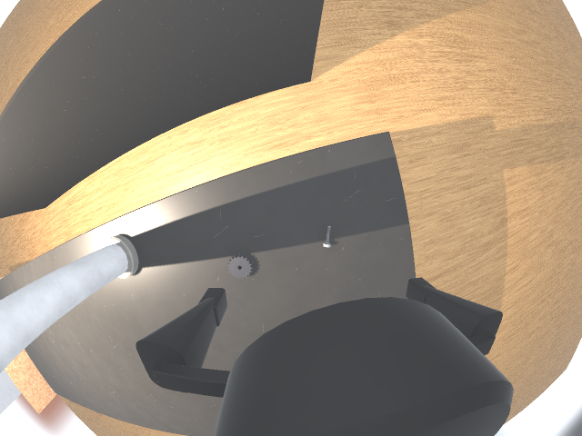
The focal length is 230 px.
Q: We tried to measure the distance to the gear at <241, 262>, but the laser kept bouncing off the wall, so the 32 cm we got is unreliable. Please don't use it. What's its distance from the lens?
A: 38 cm
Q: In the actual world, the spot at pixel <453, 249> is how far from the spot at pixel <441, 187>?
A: 34.3 cm
